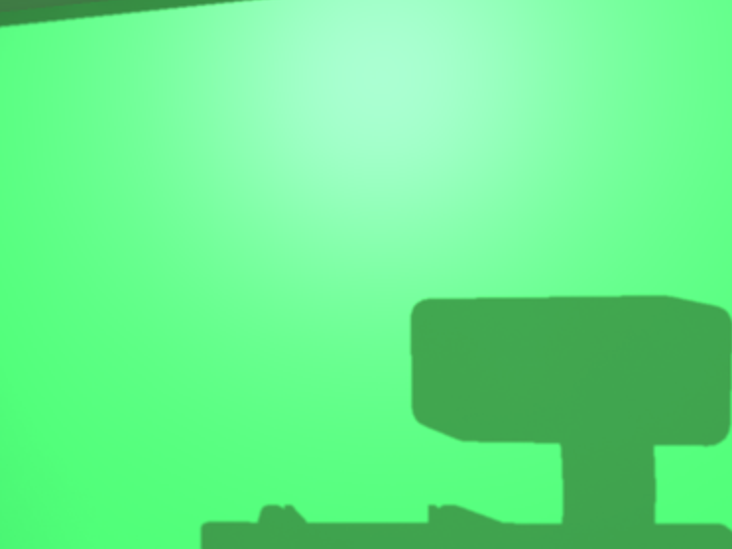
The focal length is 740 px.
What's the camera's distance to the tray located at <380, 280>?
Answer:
16.1 cm
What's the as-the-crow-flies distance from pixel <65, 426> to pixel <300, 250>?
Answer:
7.2 cm
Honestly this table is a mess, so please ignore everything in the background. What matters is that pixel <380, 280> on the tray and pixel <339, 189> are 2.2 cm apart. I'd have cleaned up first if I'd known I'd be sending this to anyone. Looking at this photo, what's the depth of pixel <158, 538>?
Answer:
17.9 cm
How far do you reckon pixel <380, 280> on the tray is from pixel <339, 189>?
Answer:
2.2 cm
